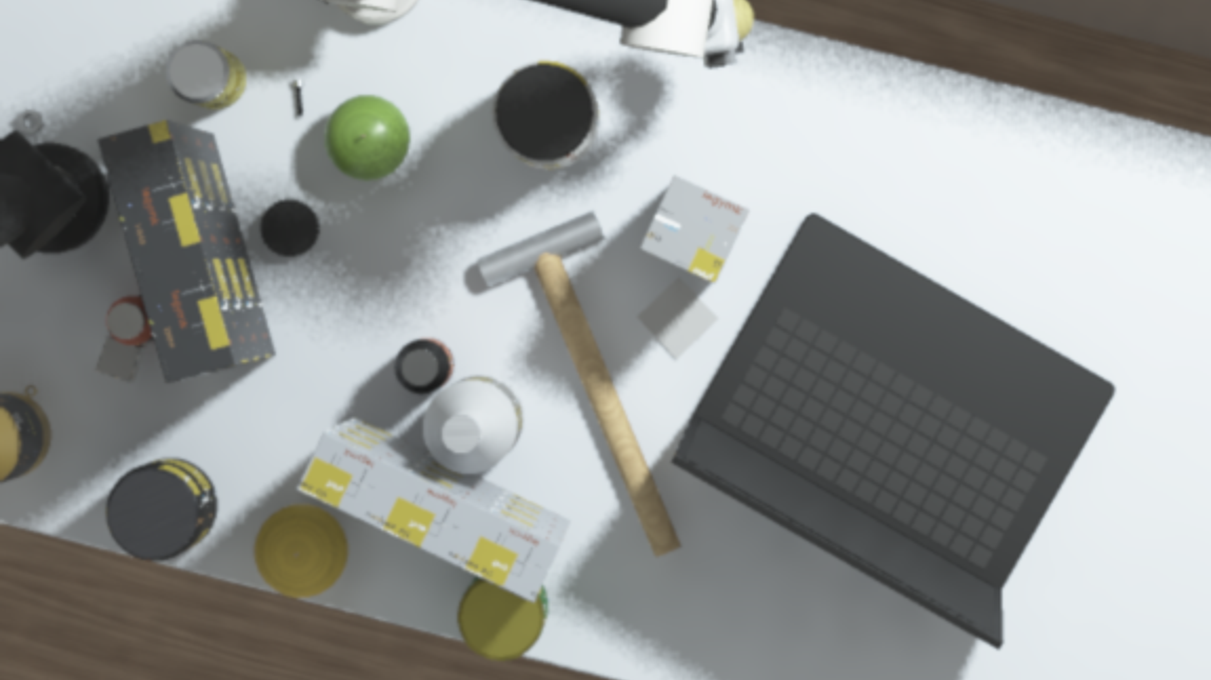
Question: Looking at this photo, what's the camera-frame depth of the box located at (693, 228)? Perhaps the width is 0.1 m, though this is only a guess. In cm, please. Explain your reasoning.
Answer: Physical size ~ 6.5 cm
Edge pixels: (658, 212), (731, 246)
Size in pixels = sqrt((731 - 658)**2 + (246 - 212)**2) = 81 px
Focal length ~ 3660 px
Depth = focal length * physical size / size in pixels = 3660 * 6.5 / 81 = 293.7 cm
